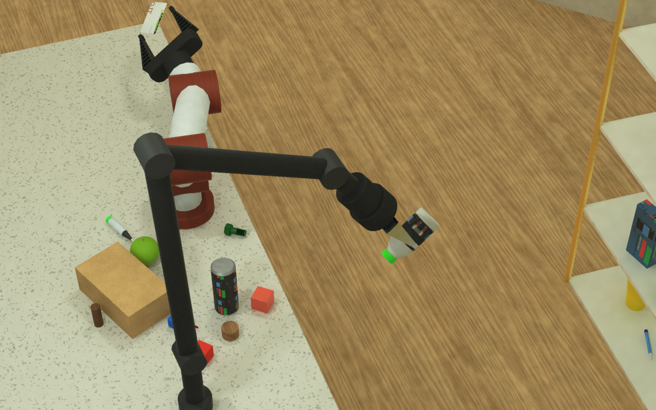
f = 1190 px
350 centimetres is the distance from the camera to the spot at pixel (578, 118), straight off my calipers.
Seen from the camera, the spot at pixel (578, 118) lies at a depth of 350 centimetres.
